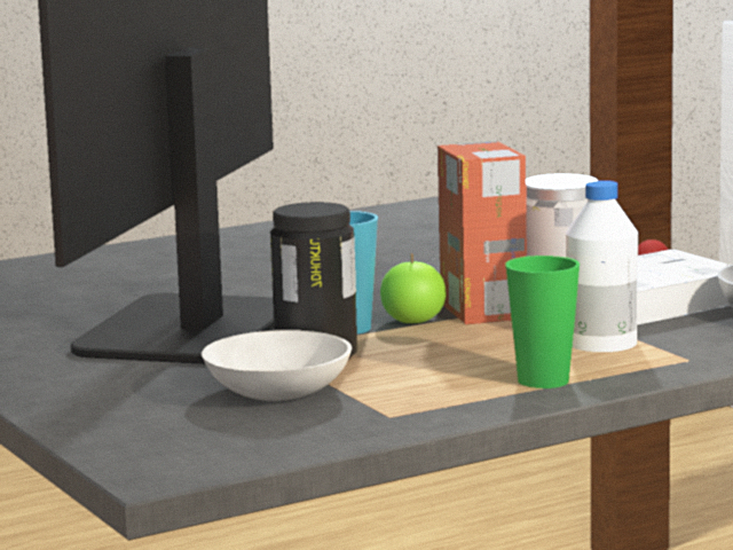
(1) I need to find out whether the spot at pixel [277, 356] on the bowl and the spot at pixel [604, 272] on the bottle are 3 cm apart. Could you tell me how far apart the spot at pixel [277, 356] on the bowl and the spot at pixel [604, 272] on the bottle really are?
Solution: My estimate is 31 cm.
